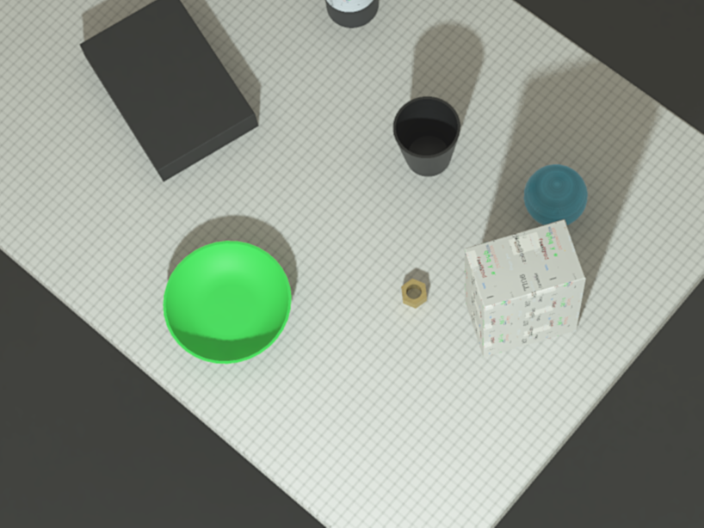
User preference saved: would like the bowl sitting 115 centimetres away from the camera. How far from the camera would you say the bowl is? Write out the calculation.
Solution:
True size: about 13.5 cm
Edge pixels: (163, 302), (290, 302)
Size in the image = 290 - 163 = 127 px
Focal length: about 1760 px
Distance = focal length * true size / size in the image = 1760 * 13.5 / 127 = 187.1 cm
